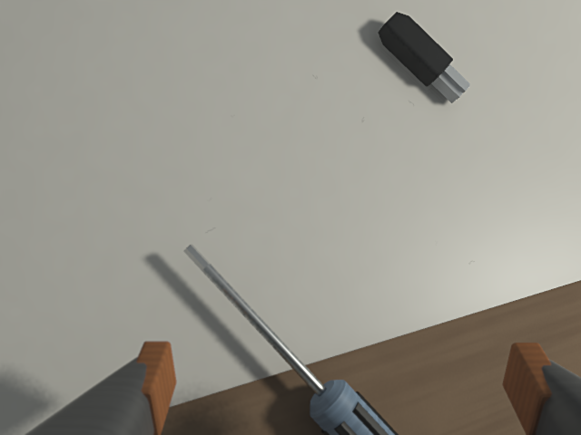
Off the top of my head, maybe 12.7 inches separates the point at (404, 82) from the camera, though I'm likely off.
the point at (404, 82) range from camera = 10.1 inches
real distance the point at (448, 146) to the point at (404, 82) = 1.6 inches
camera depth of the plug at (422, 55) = 9.8 inches
